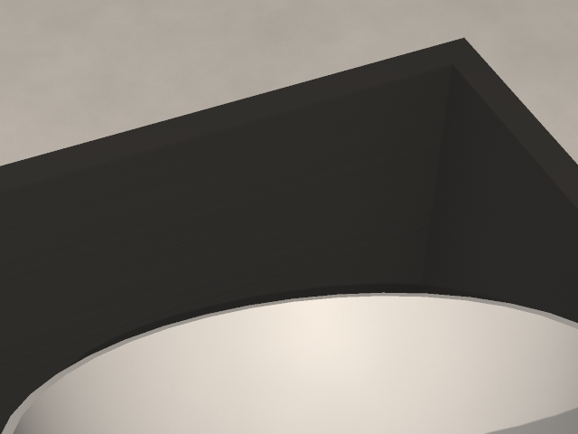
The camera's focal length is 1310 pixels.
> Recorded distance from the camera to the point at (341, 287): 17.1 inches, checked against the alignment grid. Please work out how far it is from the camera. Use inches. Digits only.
17.1
